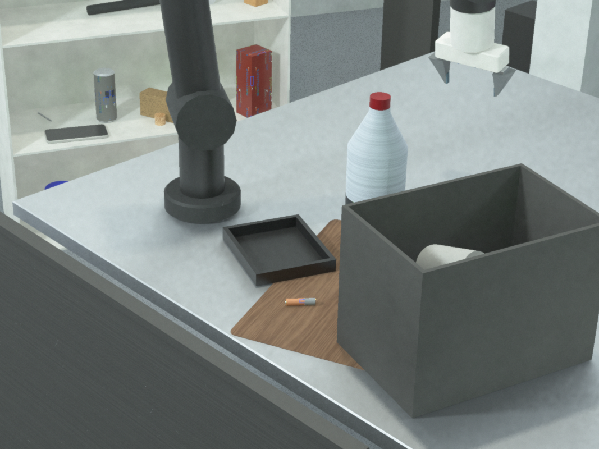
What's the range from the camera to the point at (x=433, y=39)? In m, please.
3.6 metres

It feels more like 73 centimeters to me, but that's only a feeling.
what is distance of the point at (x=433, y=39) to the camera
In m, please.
3.6 metres

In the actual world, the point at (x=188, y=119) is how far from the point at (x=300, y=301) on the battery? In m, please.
0.36 metres

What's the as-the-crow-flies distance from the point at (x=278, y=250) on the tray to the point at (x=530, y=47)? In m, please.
1.54 metres

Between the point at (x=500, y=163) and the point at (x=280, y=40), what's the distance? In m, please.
1.08 metres

